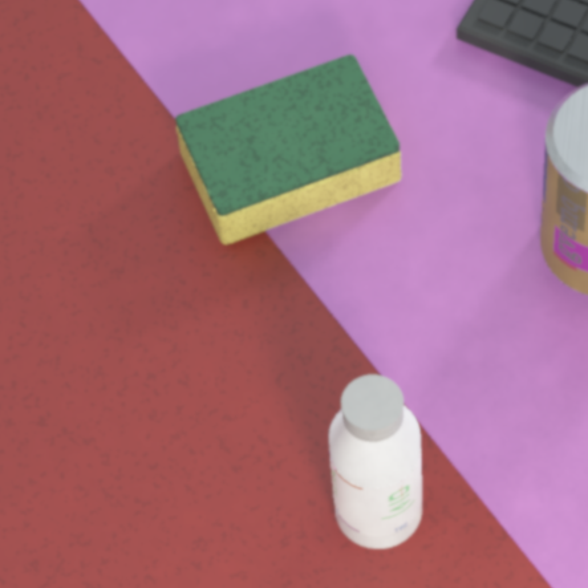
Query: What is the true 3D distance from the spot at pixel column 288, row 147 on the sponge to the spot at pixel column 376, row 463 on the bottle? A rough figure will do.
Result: 23 centimeters
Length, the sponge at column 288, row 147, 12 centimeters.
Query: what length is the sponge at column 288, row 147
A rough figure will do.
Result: 12 centimeters
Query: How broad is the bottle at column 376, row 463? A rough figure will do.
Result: 5 centimeters
